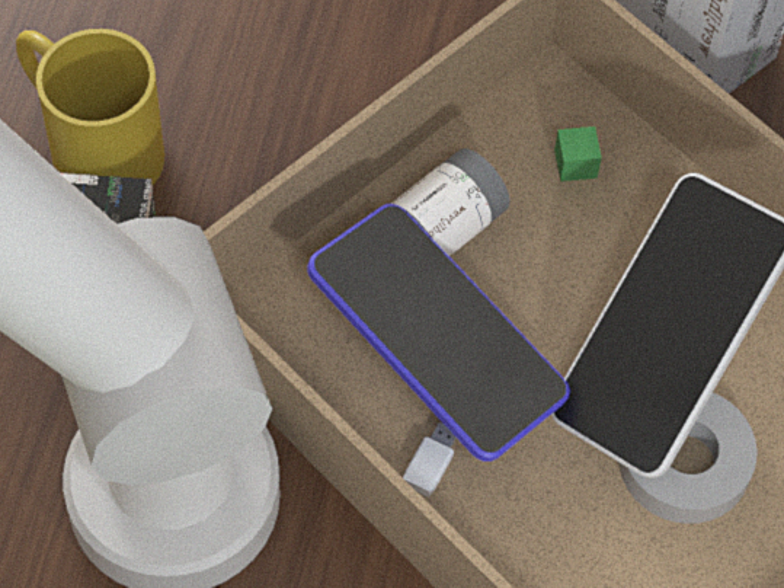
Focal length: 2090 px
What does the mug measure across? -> about 0.064 meters
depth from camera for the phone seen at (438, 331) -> about 1.115 meters
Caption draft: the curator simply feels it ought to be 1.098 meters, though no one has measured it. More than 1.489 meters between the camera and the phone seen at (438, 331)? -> no
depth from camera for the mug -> about 1.219 meters
